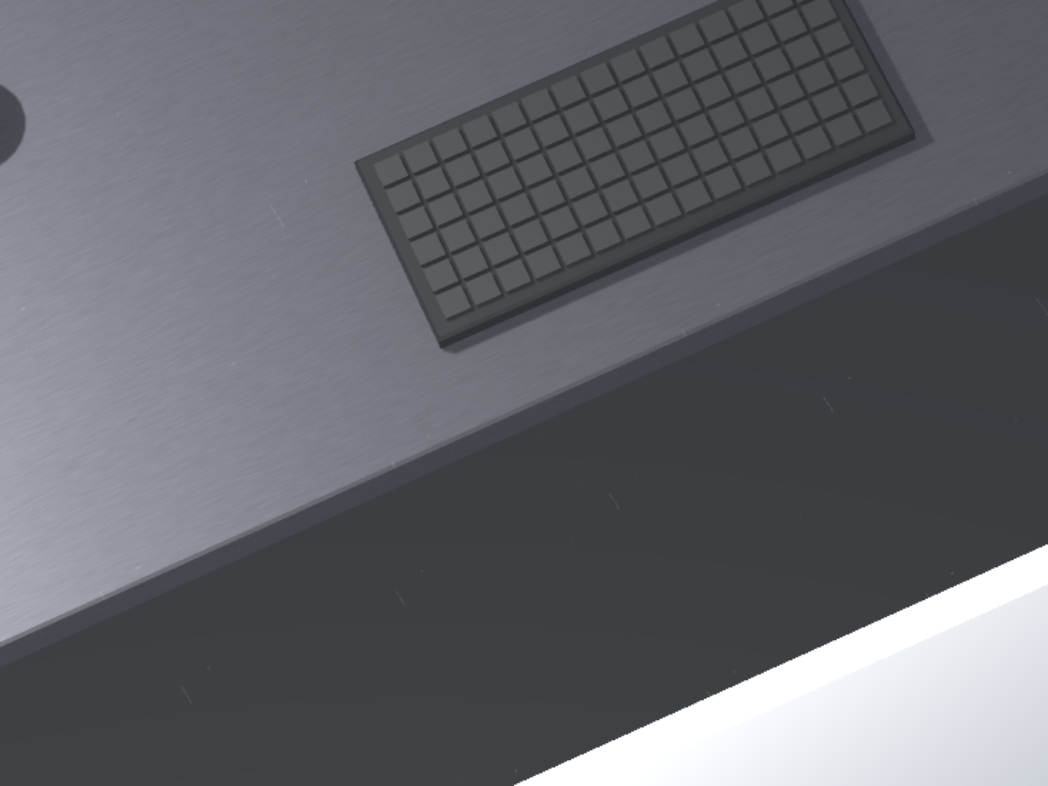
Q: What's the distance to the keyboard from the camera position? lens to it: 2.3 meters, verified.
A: 2.3 meters
